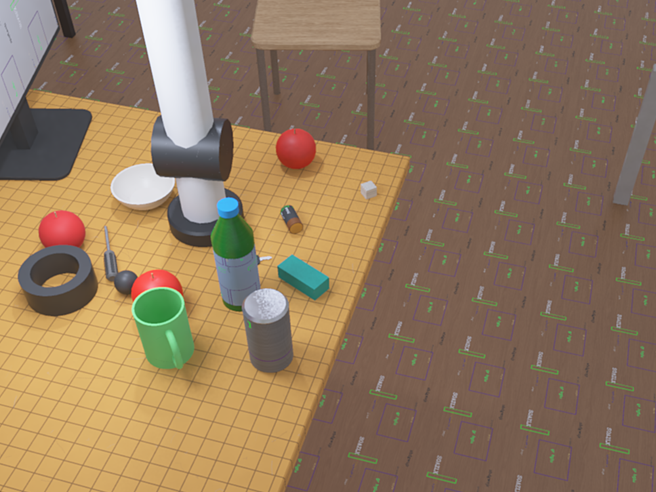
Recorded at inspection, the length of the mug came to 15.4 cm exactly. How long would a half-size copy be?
7.7 cm
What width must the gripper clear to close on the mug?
~9 cm
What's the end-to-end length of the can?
~16.4 cm
